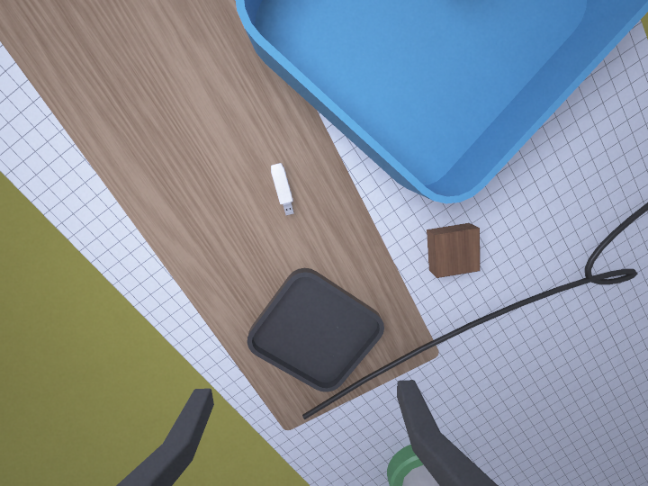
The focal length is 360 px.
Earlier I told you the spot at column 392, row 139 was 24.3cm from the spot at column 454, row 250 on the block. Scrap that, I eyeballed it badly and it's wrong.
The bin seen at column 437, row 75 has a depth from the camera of 32.7cm.
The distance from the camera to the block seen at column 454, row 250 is 35.4cm.
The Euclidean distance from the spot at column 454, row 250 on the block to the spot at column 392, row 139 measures 12.5cm.
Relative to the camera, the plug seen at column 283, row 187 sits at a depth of 33.7cm.
